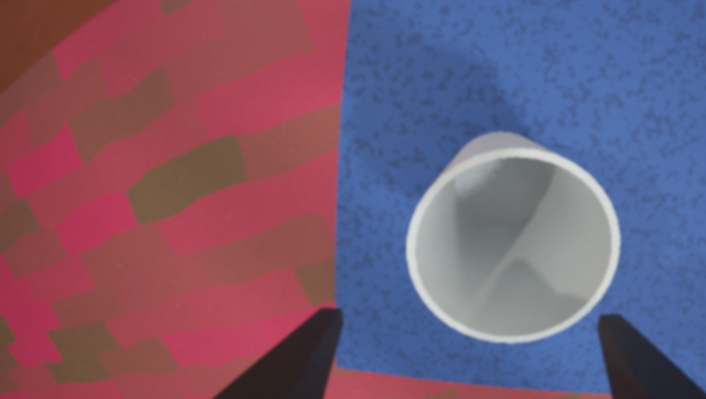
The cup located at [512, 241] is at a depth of 248 mm.
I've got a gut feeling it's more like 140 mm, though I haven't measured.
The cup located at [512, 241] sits 248 mm from the camera.
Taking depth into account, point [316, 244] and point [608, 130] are 188 mm apart.
